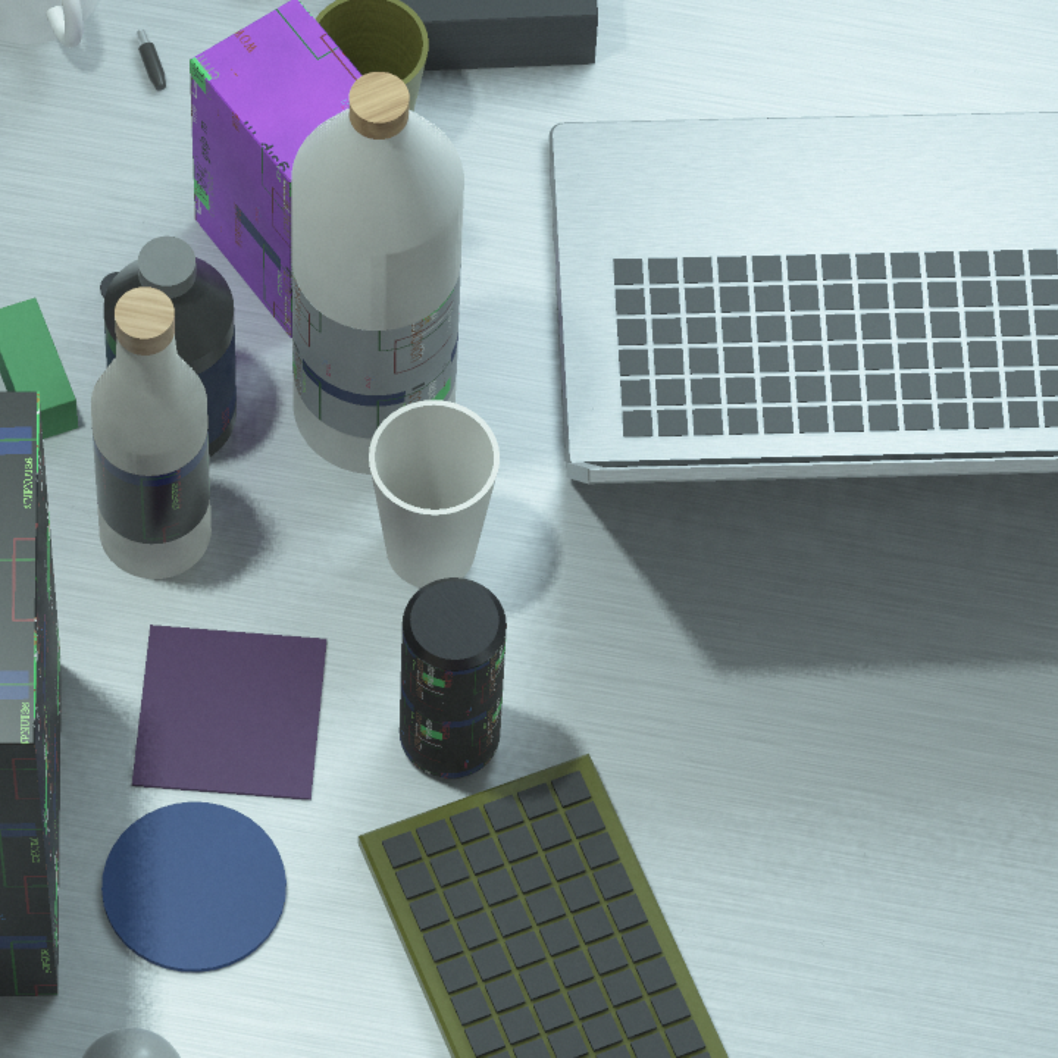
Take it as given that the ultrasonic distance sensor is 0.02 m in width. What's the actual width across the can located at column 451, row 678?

0.05 m

